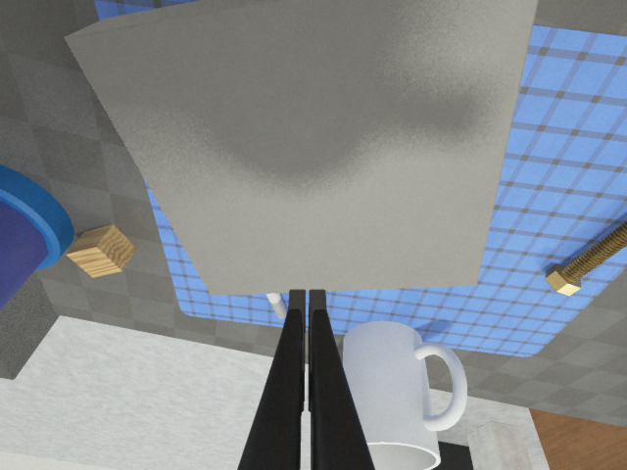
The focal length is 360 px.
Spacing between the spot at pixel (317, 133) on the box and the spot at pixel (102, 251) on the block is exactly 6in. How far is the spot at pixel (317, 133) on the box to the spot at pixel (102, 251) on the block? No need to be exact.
6in.
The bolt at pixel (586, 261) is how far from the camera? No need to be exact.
About 8in.
